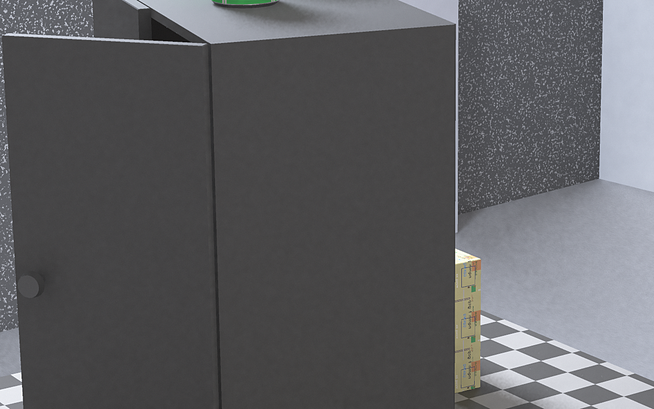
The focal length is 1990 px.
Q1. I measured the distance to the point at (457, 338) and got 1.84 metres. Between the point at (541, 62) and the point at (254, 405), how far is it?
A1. approx. 2.86 metres

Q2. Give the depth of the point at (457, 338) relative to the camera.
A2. 1.84 metres

